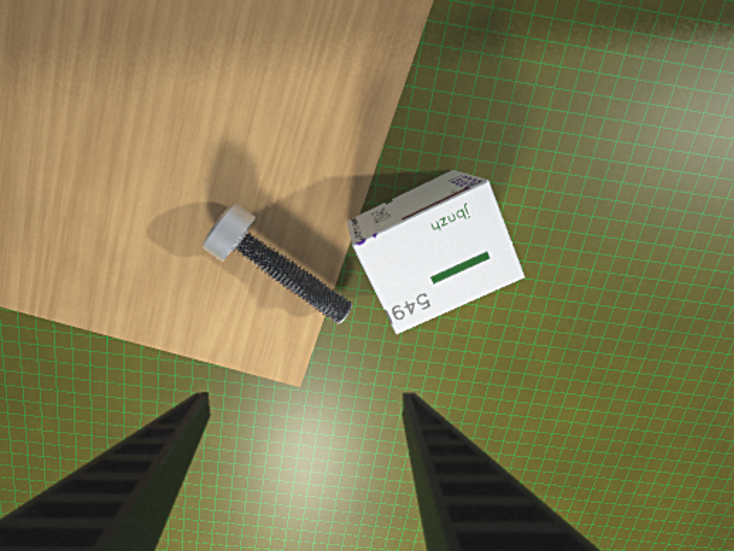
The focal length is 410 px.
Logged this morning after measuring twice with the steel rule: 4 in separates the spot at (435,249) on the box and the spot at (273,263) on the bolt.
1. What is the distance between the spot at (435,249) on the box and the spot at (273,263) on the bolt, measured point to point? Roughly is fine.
4 in
